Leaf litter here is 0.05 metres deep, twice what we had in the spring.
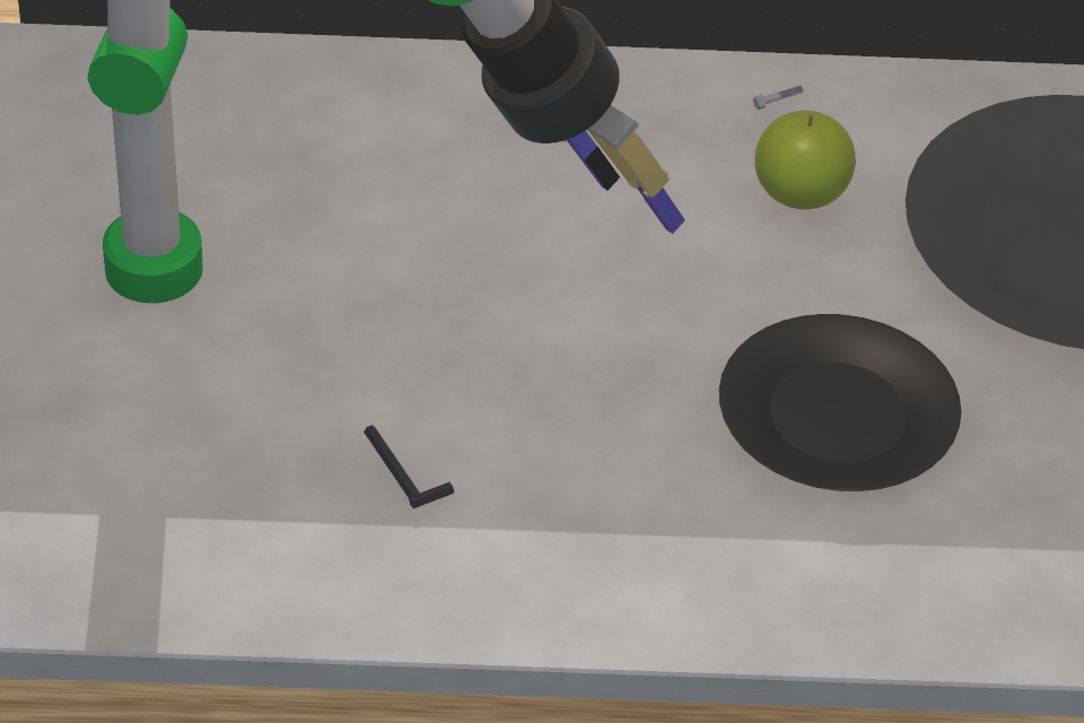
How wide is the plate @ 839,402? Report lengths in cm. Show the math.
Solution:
Depth ≈ 209.8 cm
Edges: (719, 402), (960, 402)
Apparent size = 960 - 719 = 241 px
Focal length ≈ 3120 px
Actual size = depth × apparent size / focal length = 209.8 × 241 / 3120 = 16.2 cm
